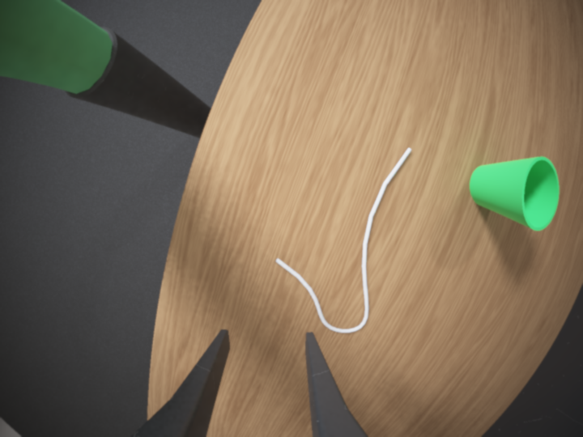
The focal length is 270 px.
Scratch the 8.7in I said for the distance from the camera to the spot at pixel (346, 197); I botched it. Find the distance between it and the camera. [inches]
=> 10in
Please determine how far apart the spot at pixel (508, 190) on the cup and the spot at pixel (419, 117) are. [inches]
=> 4.6in
